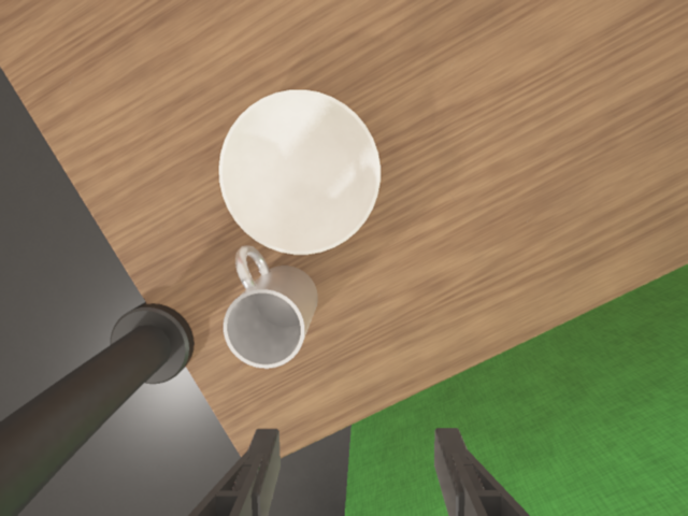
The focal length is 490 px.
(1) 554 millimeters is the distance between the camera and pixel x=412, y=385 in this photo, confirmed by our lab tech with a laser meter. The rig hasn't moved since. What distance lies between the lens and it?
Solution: 554 millimeters
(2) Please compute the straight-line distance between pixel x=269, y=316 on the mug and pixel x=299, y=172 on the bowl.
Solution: approximately 163 millimeters
